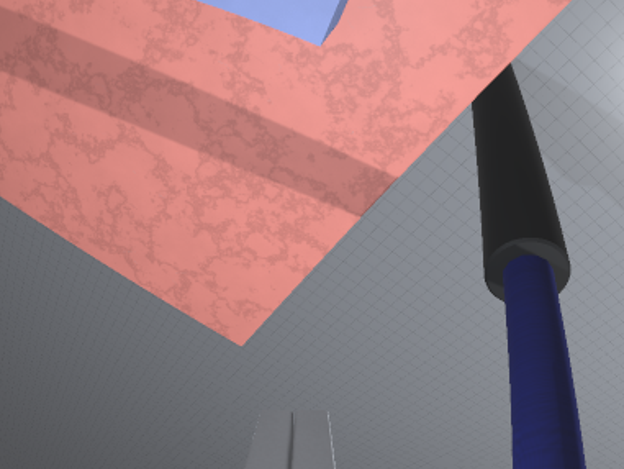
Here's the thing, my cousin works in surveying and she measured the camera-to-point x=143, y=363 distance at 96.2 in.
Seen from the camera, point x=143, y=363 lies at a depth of 96.2 in.
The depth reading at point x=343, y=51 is 22.3 in.
